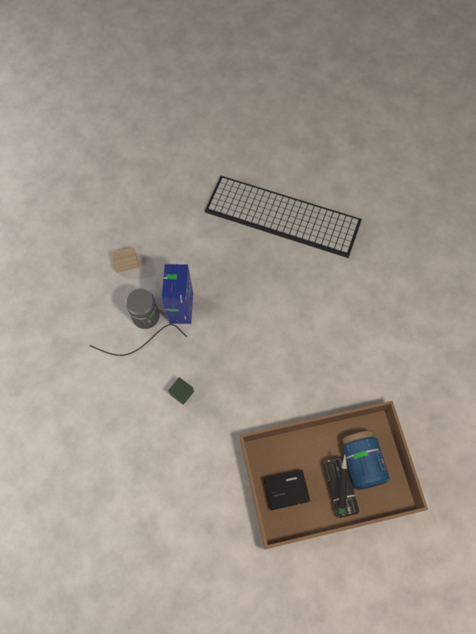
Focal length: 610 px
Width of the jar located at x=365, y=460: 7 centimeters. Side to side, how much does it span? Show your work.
True size ≈ 7.0 cm (as stated)
So the width is 7.0 cm.
